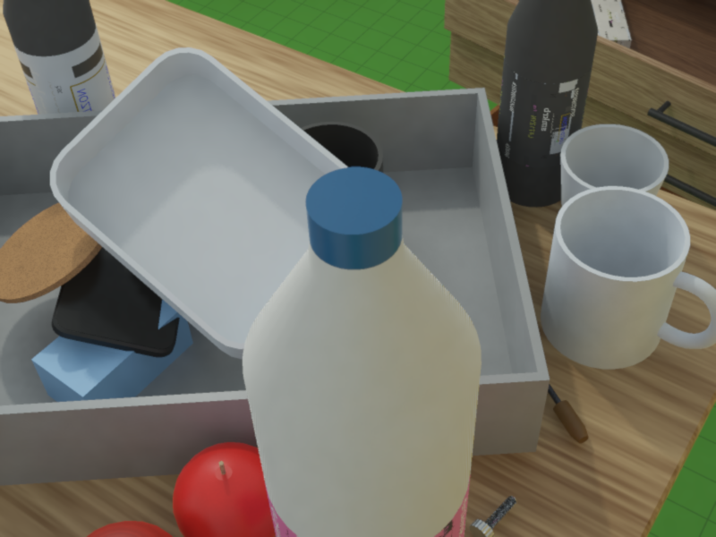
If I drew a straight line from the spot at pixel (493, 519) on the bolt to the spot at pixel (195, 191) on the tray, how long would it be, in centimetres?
26.8 cm
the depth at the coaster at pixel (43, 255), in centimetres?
63.1 cm
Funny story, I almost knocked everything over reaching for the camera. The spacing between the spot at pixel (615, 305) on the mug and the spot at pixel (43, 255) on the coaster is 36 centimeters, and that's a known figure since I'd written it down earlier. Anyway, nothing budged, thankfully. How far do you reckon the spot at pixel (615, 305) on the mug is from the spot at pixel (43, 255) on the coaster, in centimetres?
36 cm
